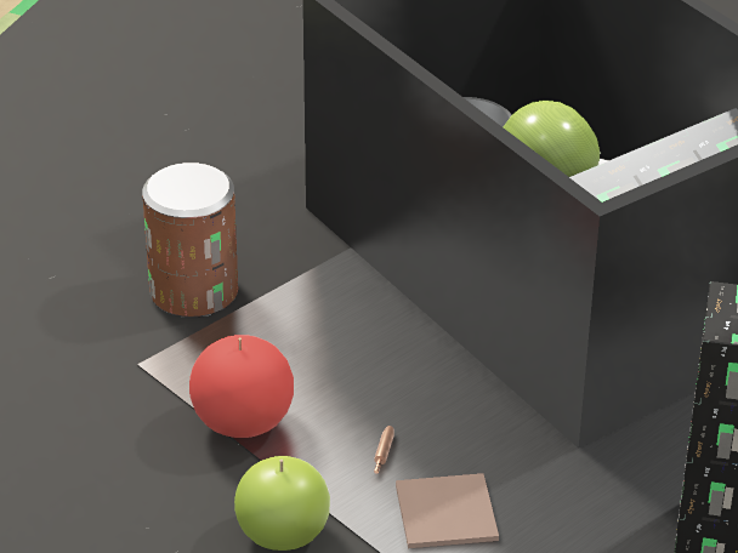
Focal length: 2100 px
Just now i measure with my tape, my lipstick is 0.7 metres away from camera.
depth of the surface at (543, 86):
1.9 metres
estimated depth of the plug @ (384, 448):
1.6 metres
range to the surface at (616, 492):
1.6 metres
